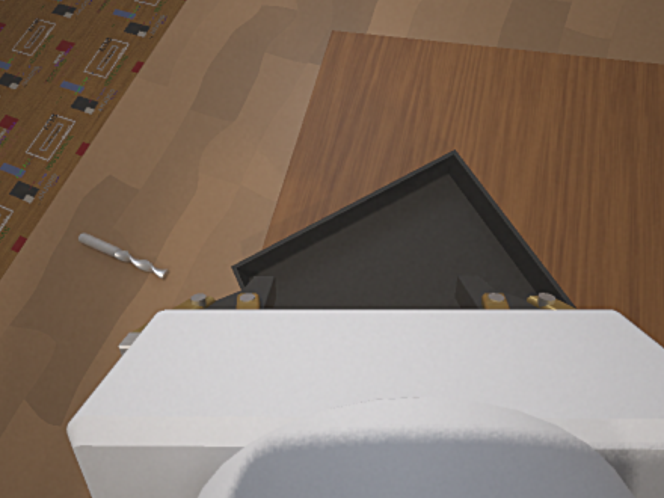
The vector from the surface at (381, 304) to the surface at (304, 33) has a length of 11.1 inches.
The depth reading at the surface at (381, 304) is 10.9 inches.
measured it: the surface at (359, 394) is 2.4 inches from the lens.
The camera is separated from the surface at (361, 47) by 15.1 inches.
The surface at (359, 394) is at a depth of 2.4 inches.
